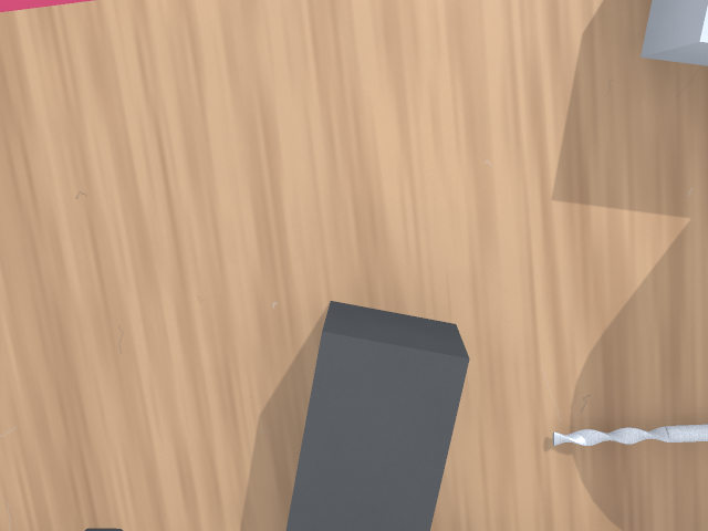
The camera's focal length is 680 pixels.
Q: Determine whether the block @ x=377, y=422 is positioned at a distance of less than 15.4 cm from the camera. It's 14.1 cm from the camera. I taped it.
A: Yes
